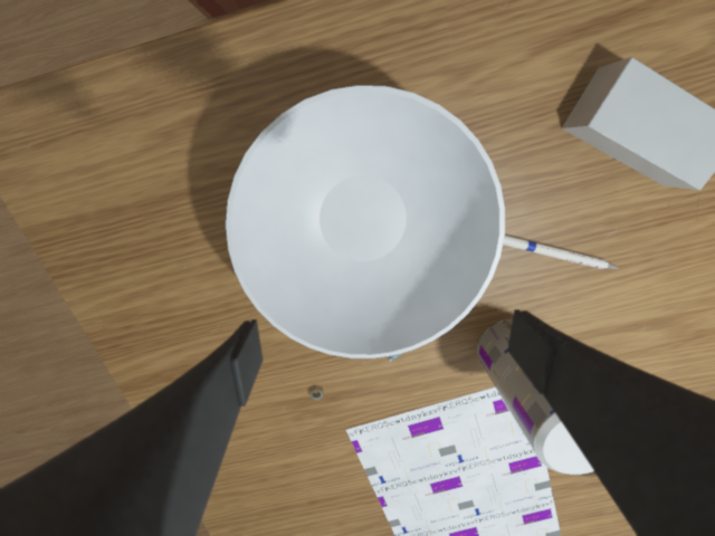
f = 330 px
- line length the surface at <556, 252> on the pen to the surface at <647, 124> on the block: 11.3 centimeters
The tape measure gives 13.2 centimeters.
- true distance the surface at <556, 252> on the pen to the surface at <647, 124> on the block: 13.2 centimeters
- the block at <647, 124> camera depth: 28.3 centimeters
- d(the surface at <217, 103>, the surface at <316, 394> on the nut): 34.2 centimeters
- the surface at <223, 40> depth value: 28.9 centimeters
